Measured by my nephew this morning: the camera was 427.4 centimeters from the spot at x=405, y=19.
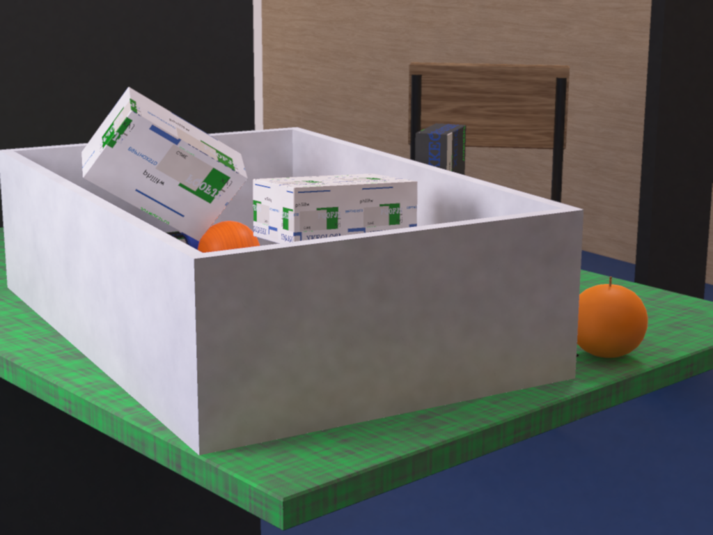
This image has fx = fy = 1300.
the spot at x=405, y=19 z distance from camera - 427.4 centimeters
